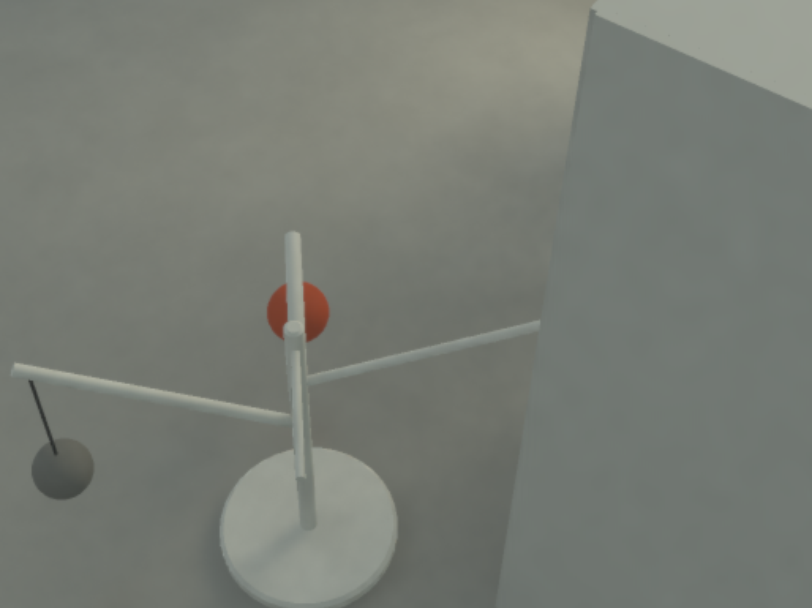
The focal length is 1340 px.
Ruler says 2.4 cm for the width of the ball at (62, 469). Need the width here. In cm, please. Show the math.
Physical size ≈ 2.4 cm (from the question)
Answer: 2.4 cm
